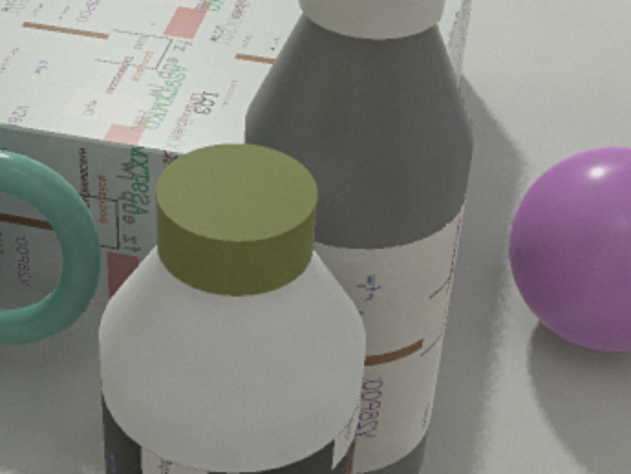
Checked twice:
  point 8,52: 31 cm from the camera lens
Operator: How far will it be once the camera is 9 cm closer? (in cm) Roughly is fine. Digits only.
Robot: 22
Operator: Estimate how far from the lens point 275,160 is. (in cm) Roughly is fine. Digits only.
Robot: 21
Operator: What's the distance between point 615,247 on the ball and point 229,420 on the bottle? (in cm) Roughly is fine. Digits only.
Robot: 11
